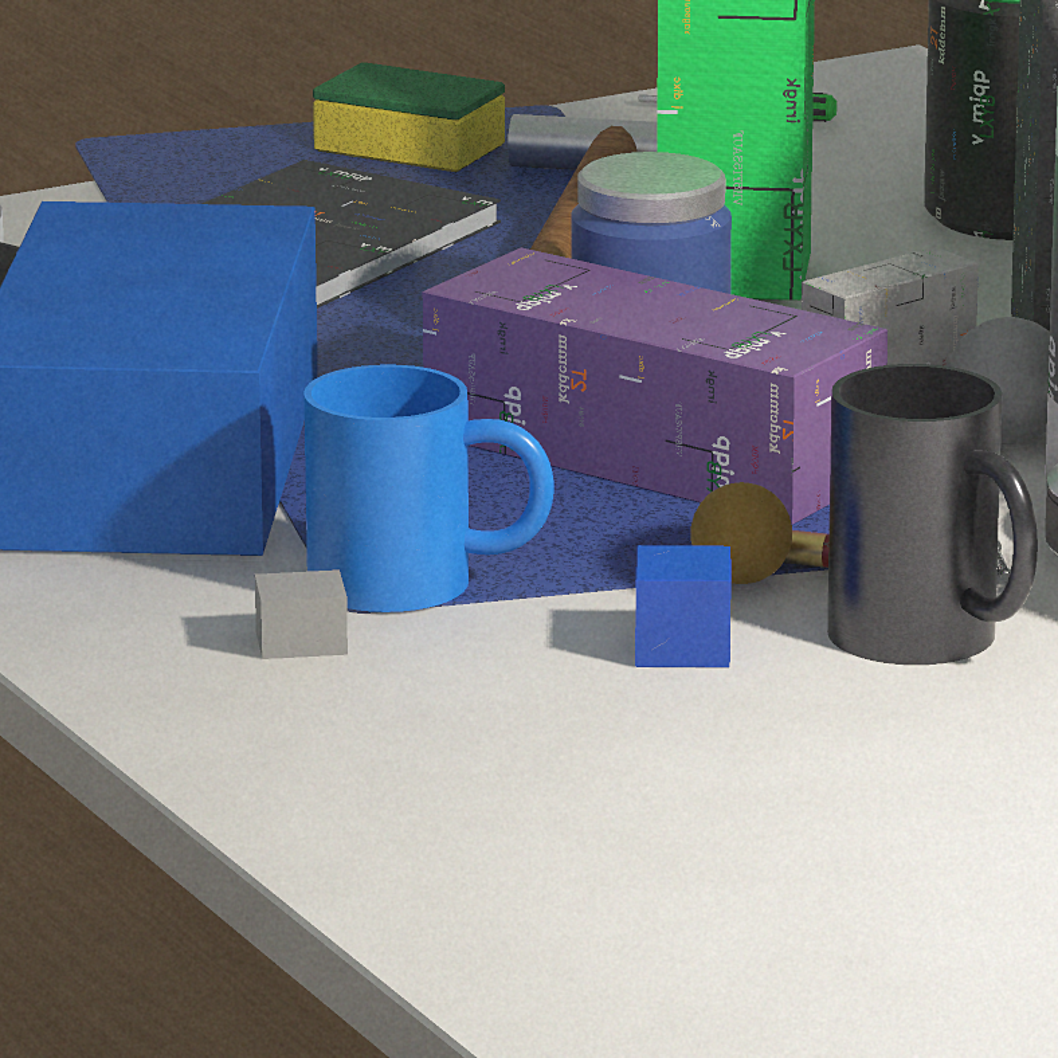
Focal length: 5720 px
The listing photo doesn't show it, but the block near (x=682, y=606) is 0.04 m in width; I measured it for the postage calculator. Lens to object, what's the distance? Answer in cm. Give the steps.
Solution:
Real size ~ 4.0 cm (from the question)
Edge pixels: (635, 606), (729, 606)
Apparent size = 729 - 635 = 94 px
Distance from the camera = focal length * real size / apparent size = 5720 * 4.0 / 94 = 243.4 cm
